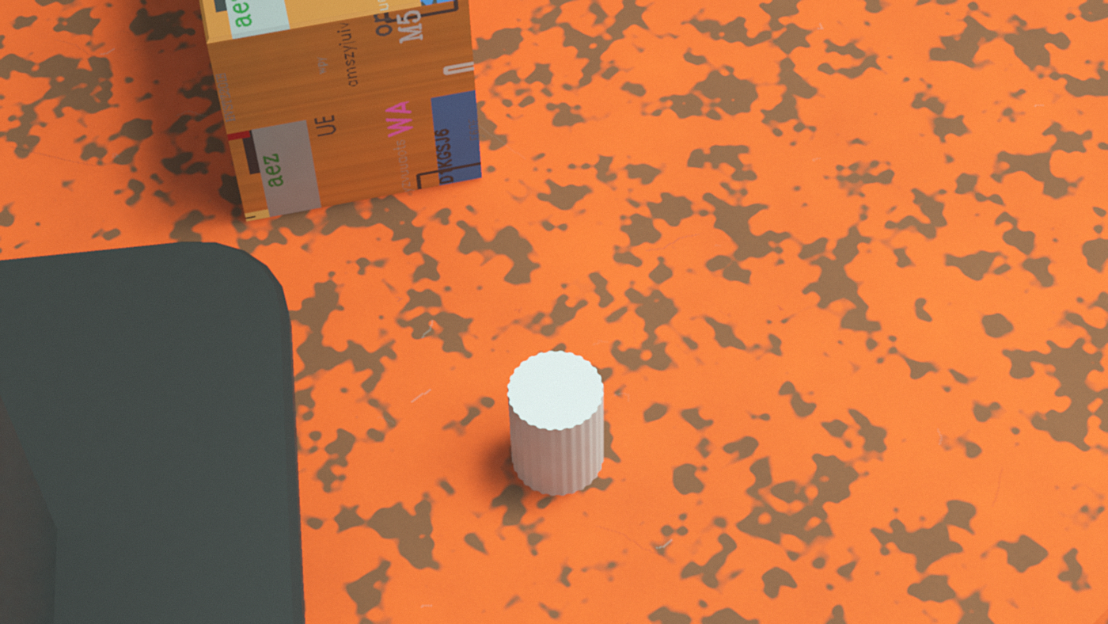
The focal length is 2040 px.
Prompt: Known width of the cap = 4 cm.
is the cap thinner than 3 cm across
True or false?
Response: false

